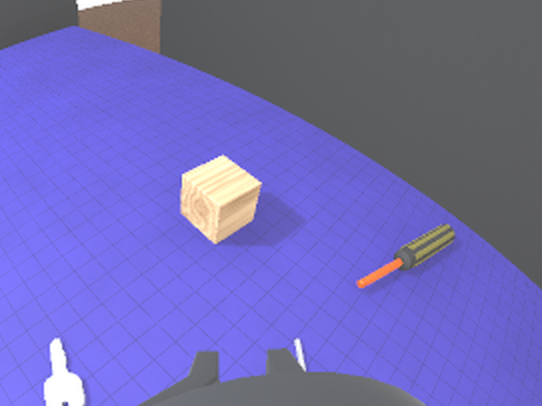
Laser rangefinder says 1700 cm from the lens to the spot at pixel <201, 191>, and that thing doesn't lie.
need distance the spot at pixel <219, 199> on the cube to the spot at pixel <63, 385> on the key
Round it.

13 cm

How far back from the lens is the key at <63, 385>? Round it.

13 cm

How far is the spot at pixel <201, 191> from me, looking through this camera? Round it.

It looks closer to 20 cm, so I'd double-check that 1700 cm.

